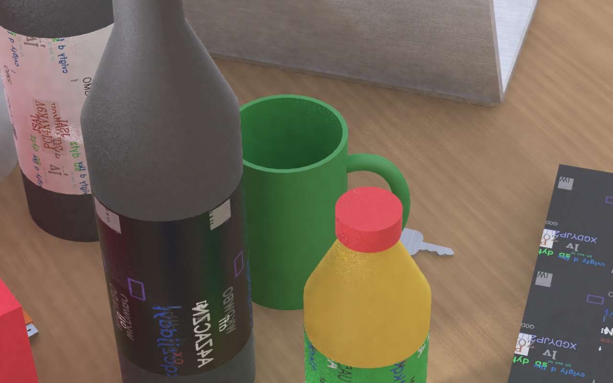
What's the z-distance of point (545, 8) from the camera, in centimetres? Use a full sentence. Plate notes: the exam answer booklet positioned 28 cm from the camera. The z-distance from the camera to point (545, 8) is 103 cm.
